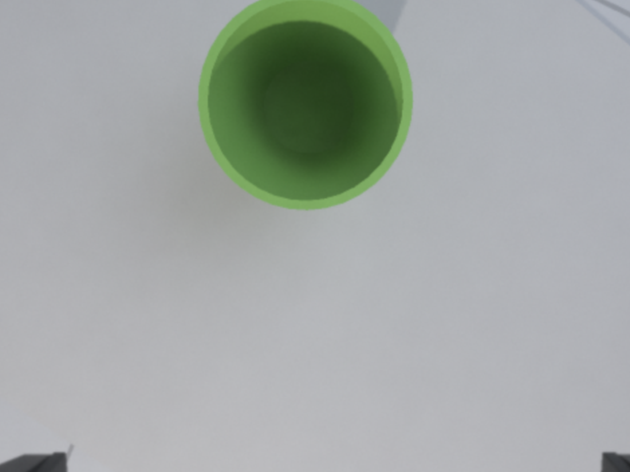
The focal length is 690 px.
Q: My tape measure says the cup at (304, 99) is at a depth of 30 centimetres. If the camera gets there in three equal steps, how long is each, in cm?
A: 10 centimetres
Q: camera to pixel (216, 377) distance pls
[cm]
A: 33 centimetres
